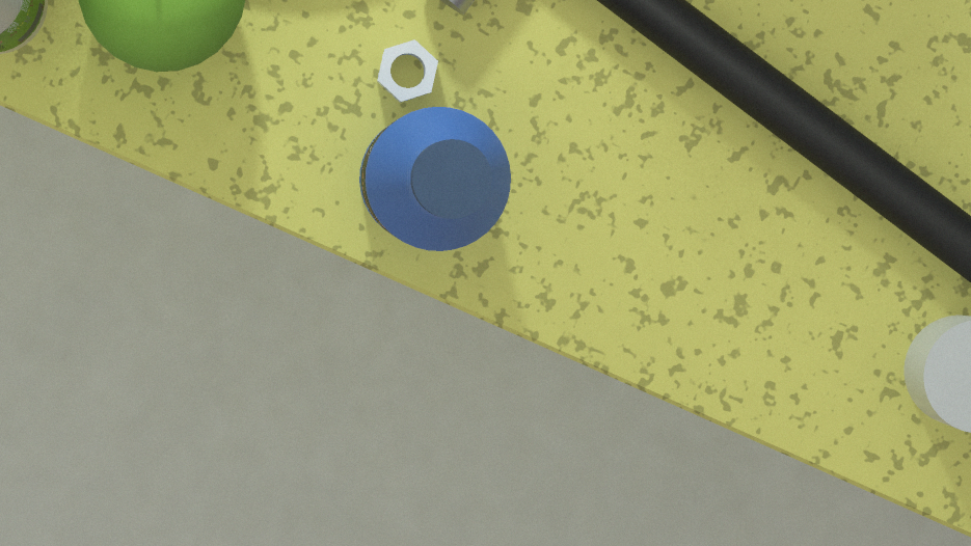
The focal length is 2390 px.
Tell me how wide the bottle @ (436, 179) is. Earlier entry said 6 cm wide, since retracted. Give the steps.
Depth ~ 98.3 cm
Endpoints: (386, 229), (489, 127)
Size in pixels = sqrt((489 - 386)**2 + (229 - 127)**2) = 145 px
Actual size = depth * size in pixels / focal length = 98.3 * 145 / 2390 = 6.0 cm
